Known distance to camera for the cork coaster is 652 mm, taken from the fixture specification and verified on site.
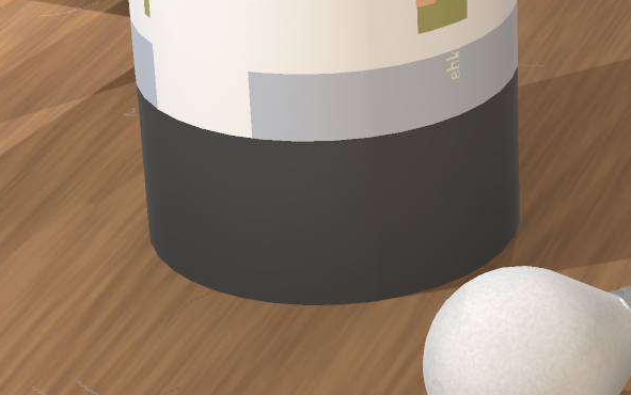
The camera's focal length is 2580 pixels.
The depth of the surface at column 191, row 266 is 584 mm.
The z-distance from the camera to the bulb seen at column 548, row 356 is 486 mm.
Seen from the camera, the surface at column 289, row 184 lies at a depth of 560 mm.
